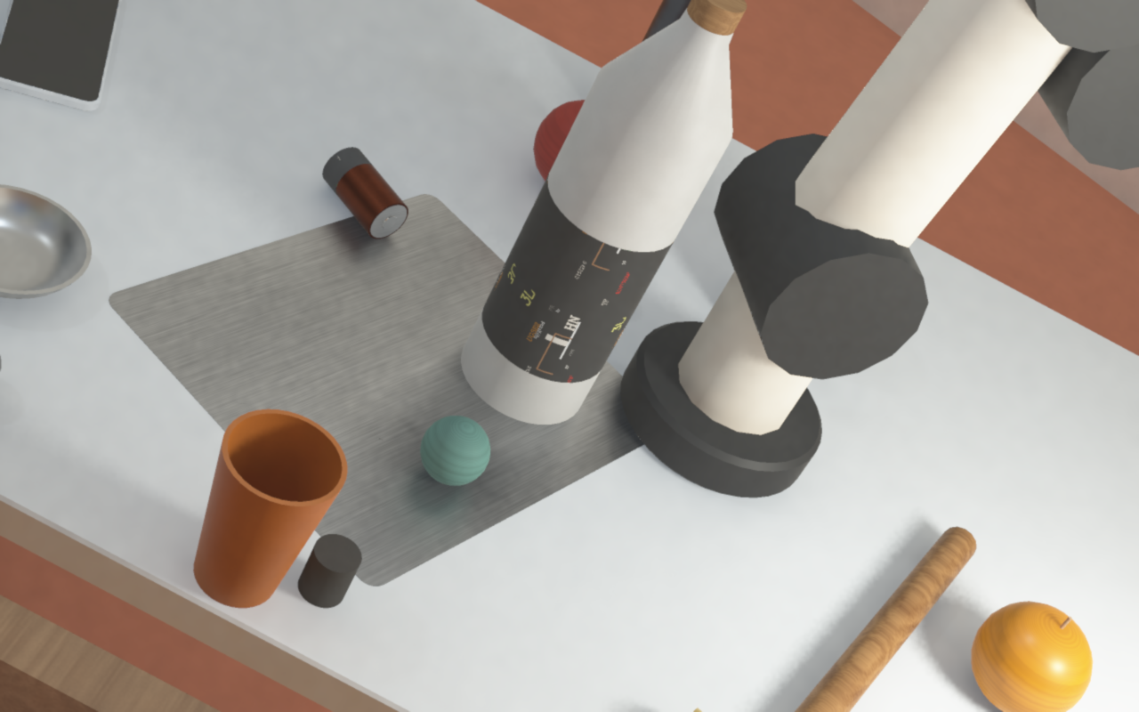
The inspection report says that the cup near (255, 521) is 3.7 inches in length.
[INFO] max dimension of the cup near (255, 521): 3.7 inches
